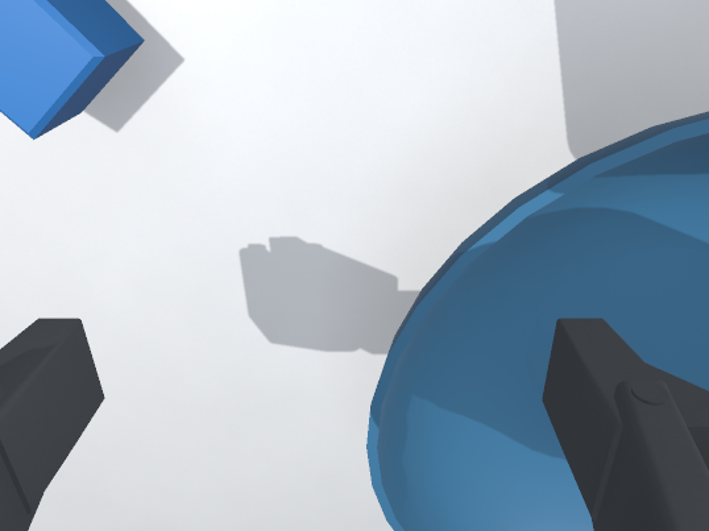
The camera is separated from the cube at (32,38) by 121 mm.
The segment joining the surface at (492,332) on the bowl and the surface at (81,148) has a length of 143 mm.
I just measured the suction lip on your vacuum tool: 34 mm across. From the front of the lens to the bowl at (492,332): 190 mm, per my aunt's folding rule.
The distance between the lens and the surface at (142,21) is 147 mm.
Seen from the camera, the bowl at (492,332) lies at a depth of 190 mm.
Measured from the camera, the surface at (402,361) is 161 mm away.
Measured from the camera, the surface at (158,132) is 162 mm away.
